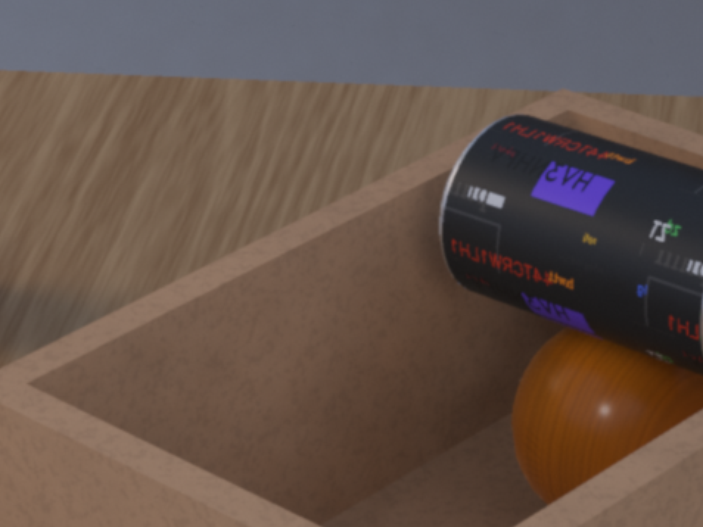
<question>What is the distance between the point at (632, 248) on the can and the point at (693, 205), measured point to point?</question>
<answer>about 0.024 metres</answer>
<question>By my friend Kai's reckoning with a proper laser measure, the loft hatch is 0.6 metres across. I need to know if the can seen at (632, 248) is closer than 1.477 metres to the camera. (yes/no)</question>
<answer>yes</answer>
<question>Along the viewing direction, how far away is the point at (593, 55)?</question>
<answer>about 3.1 metres</answer>
